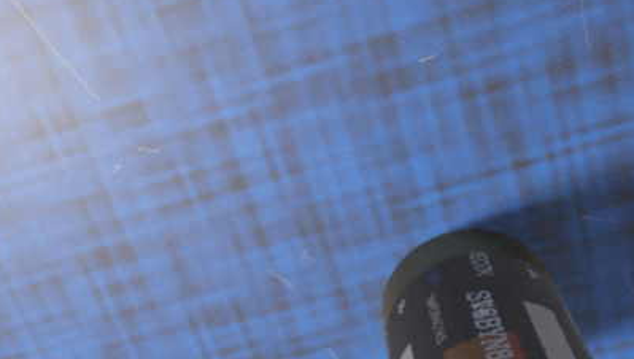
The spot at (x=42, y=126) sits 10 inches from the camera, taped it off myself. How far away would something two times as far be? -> 20 inches.
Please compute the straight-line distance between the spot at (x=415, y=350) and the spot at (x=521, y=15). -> 3.5 inches.
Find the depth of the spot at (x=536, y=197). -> 10.4 inches.
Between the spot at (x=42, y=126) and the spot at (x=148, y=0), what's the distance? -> 1.8 inches.
